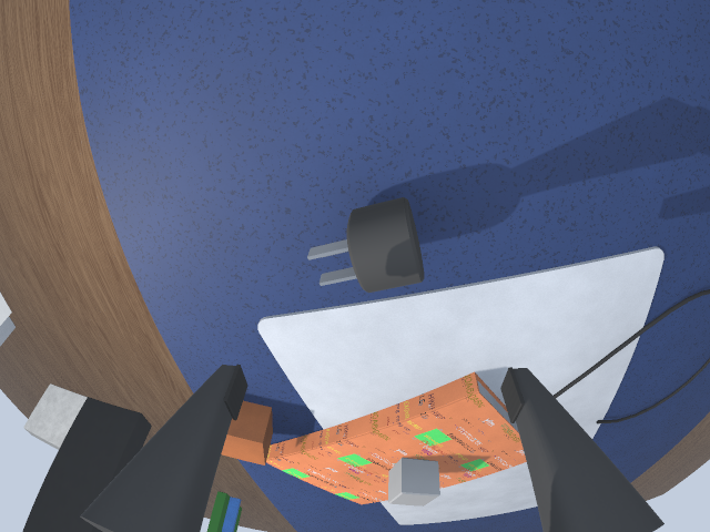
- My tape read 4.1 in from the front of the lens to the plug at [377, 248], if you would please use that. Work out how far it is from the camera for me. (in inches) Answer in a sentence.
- The plug at [377, 248] sits 4.1 in from the camera.
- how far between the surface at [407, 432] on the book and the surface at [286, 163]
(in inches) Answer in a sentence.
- Taking depth into account, the surface at [407, 432] on the book and the surface at [286, 163] are 6.4 in apart.
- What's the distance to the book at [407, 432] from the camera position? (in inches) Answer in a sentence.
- In camera coordinates, the book at [407, 432] has a depth of 7.5 in.
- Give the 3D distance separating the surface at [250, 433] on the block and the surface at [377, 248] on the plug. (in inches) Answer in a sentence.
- The surface at [250, 433] on the block and the surface at [377, 248] on the plug are 6.3 in apart.
